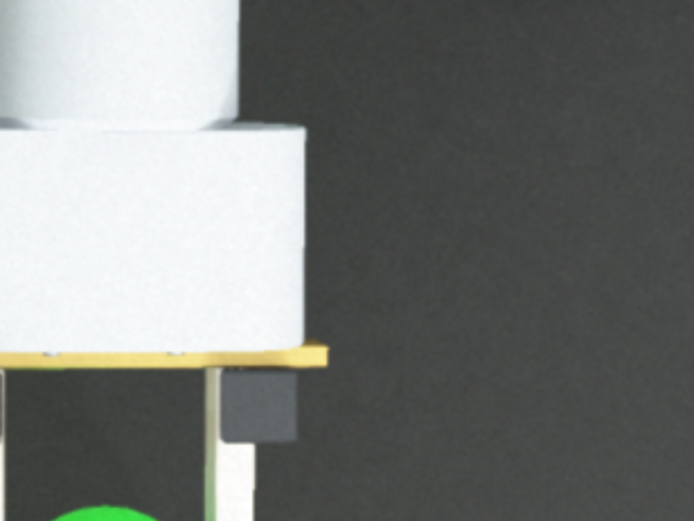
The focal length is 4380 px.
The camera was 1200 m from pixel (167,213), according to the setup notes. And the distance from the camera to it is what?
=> It looks closer to 1187 mm, so I'd double-check that 1200 m.
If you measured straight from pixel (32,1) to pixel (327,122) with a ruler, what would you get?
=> around 198 mm
